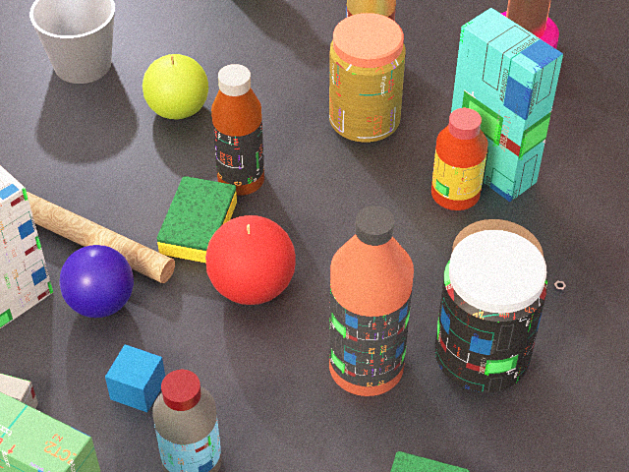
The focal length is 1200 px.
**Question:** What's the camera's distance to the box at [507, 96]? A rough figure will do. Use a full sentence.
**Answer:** The box at [507, 96] is at a depth of 112 cm.

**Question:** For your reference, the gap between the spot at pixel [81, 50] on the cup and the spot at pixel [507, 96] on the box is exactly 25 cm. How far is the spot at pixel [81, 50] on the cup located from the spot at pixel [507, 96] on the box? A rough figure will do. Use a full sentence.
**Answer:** The Euclidean distance from the spot at pixel [81, 50] on the cup to the spot at pixel [507, 96] on the box measures 25 cm.

